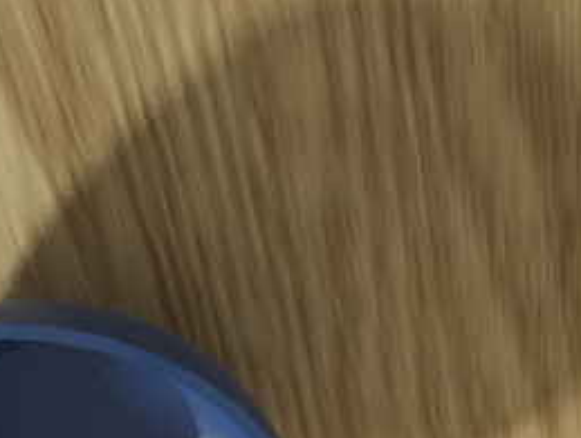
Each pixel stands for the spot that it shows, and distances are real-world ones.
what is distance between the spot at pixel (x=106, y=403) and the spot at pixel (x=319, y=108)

approximately 0.081m

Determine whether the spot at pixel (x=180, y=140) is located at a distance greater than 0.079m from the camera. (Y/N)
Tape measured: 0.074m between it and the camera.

N

